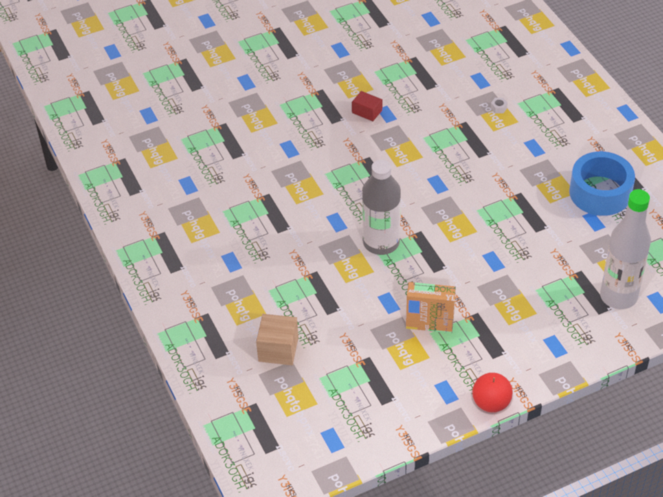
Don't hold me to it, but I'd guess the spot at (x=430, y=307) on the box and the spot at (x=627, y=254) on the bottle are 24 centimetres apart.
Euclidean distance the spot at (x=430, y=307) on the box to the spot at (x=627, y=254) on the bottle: 31 centimetres
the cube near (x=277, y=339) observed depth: 214 centimetres
